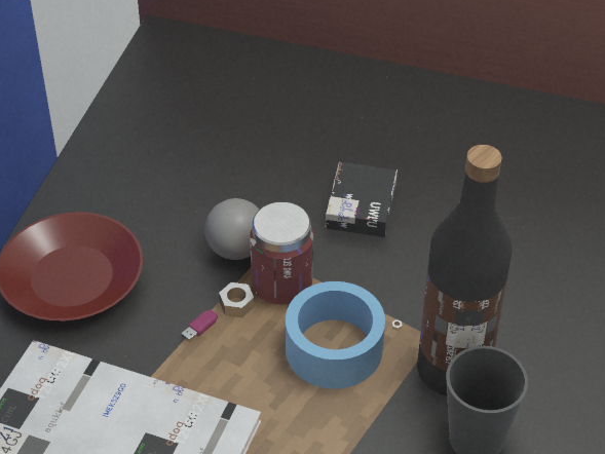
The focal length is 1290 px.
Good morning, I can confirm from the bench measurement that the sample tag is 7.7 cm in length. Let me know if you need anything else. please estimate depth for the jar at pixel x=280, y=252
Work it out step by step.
Actual size ~ 10.8 cm
Edge pixels: (281, 202), (281, 303)
Size in pixels = 303 - 202 = 101 px
Distance = focal length * actual size / size in pixels = 1290 * 10.8 / 101 = 137.9 cm
